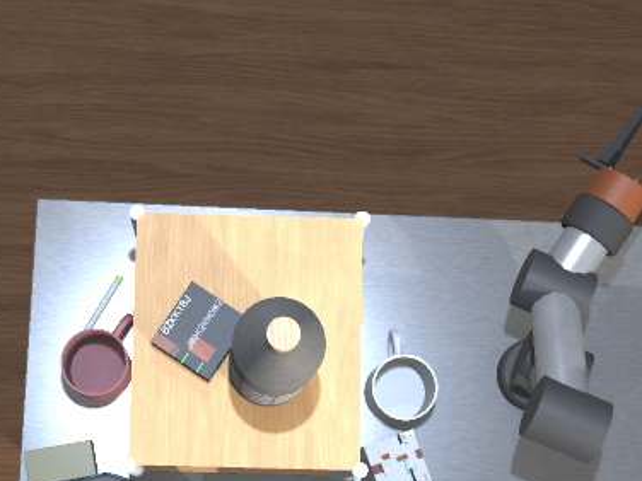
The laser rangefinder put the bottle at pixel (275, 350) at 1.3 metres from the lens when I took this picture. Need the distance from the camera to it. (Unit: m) Depth: 1.3 meters.
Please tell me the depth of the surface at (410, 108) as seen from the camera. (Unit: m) 2.8 meters from the camera.
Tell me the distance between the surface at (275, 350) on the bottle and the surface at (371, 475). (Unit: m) It comes to 0.49 meters.
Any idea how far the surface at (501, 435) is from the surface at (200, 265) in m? 0.52 meters
